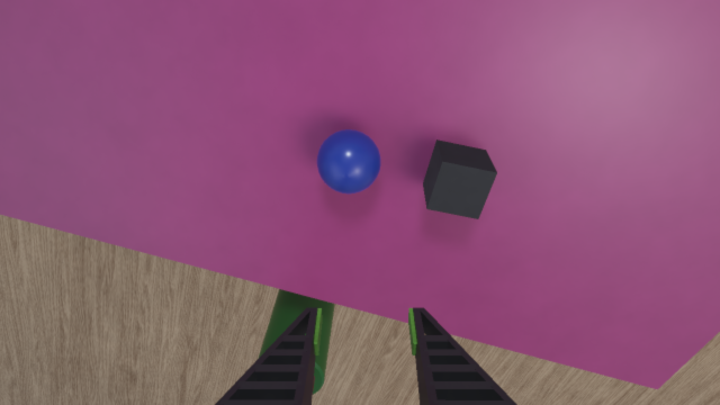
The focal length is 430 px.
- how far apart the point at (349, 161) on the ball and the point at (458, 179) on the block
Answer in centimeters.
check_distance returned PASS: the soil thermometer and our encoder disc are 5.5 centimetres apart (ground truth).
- I get 9.4 centimeters.
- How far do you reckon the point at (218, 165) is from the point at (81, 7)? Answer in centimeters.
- About 16.8 centimeters apart.
